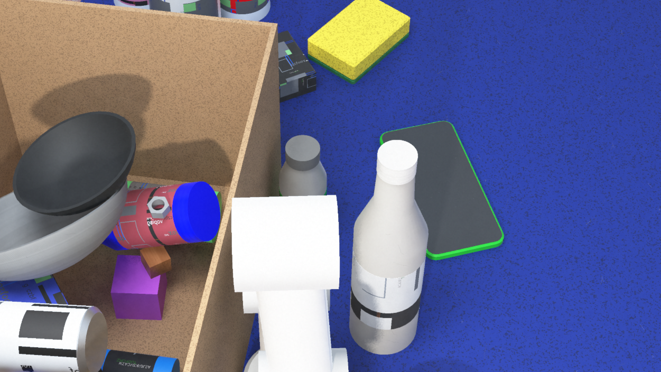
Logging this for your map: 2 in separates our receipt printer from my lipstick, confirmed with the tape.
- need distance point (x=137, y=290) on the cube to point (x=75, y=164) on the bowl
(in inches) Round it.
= 5
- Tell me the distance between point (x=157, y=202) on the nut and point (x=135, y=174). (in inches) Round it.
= 7
